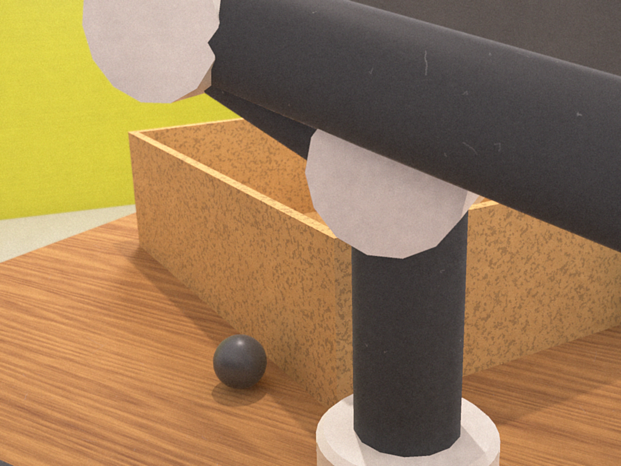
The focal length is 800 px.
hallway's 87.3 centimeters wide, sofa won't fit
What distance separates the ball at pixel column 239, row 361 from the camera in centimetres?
52.5 centimeters
